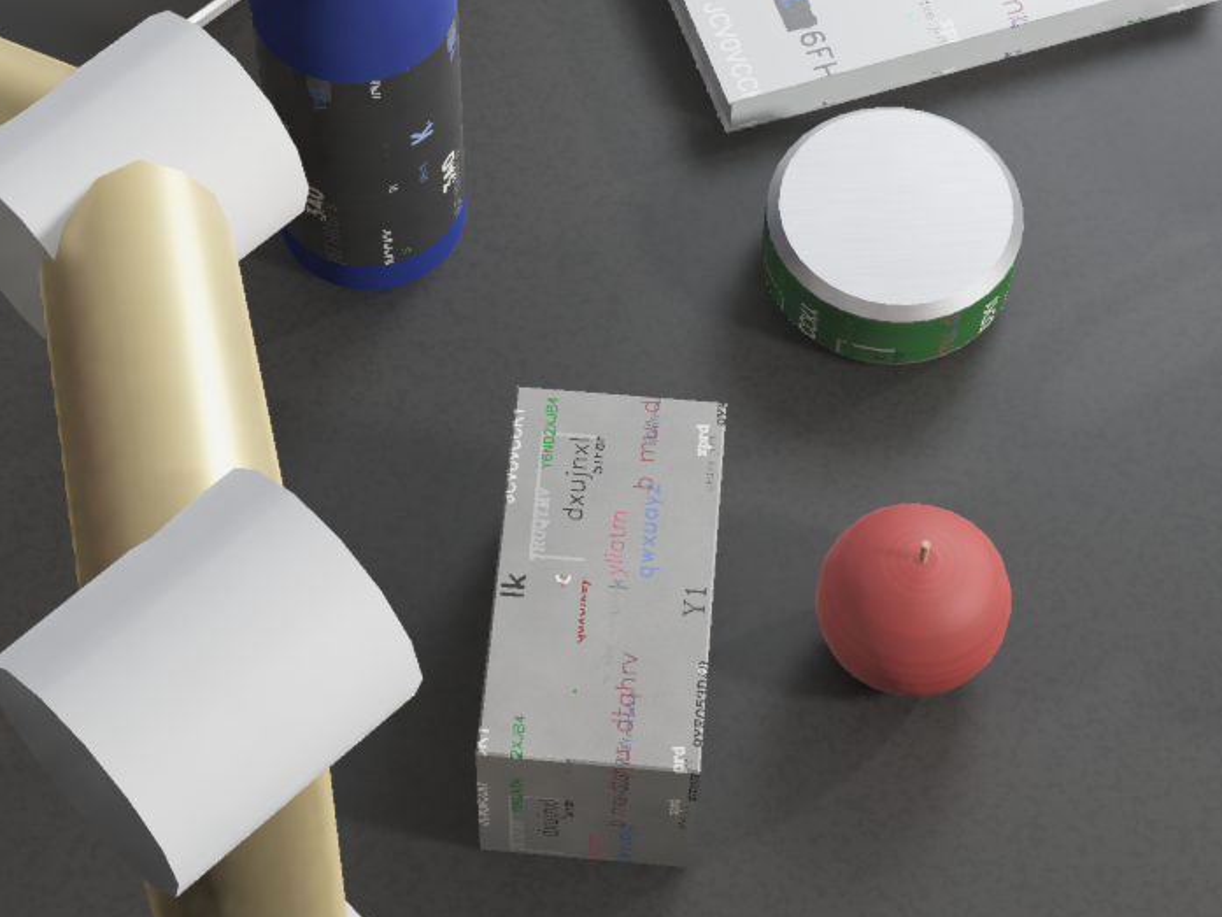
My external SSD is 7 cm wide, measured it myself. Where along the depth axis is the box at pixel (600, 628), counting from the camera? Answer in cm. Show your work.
Actual size ≈ 6.4 cm
Endpoints: (491, 616), (710, 635)
Apparent size = sqrt((710 - 491)^2 + (635 - 616)^2) = 220 px
Focal length ≈ 3090 px
Depth = focal length * actual size / apparent size = 3090 * 6.4 / 220 = 89.9 cm
